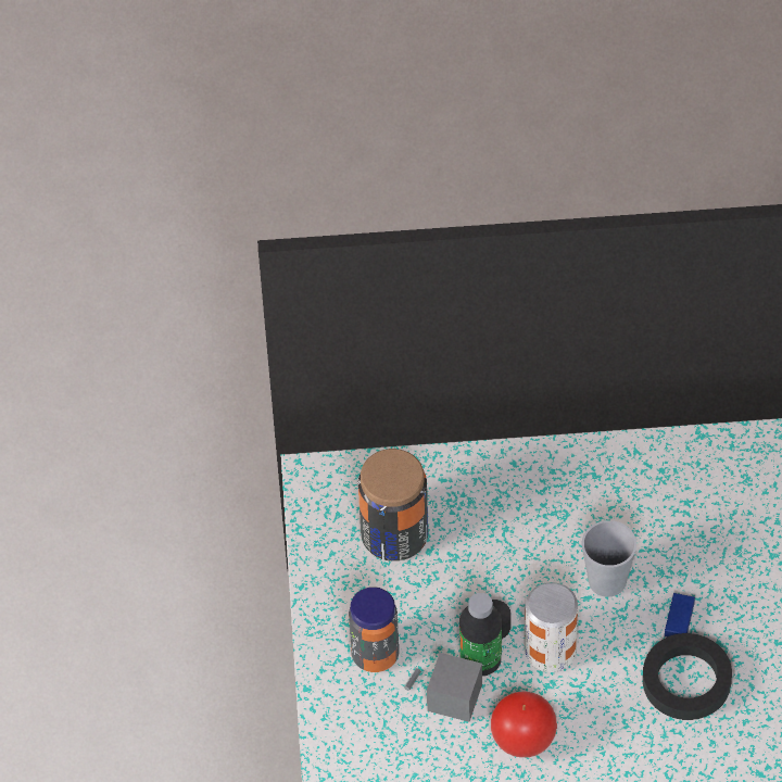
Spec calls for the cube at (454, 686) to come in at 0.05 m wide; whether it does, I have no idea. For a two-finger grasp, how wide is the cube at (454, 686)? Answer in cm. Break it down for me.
Distance ≈ 468.1 cm
Edge pixels: (430, 680), (478, 693)
Span in the image = √((478 − 430)² + (693 − 680)²) = 50 px
Focal length ≈ 3720 px
Physical span = distance × span in the image / focal length = 468.1 × 50 / 3720 = 6.3 cm
